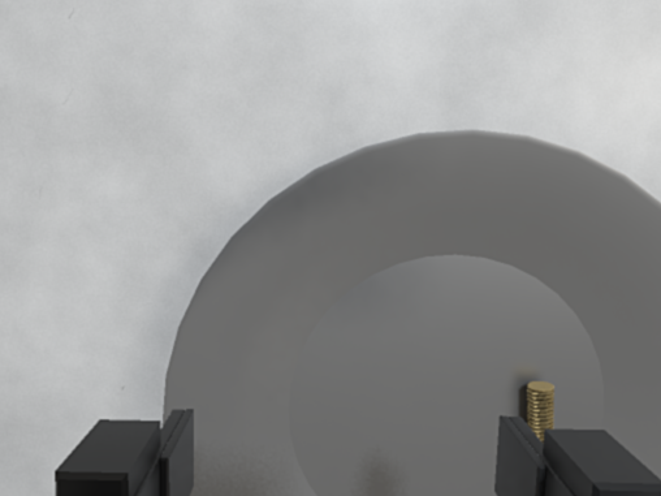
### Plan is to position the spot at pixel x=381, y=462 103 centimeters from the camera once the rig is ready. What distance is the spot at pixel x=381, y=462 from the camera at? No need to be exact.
about 30 centimeters

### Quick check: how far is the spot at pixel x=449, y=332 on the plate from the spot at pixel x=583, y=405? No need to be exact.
about 8 centimeters

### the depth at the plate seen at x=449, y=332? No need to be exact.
about 29 centimeters

